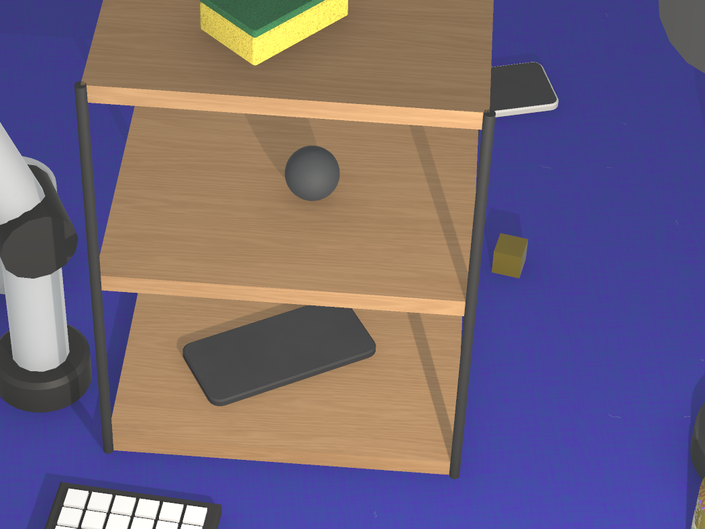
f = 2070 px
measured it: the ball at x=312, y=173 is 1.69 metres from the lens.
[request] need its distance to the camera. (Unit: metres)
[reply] 1.69
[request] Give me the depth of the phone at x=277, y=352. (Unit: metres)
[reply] 1.85
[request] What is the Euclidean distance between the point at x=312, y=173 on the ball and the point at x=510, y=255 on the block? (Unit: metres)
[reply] 0.32
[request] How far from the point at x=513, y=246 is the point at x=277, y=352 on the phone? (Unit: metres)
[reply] 0.26
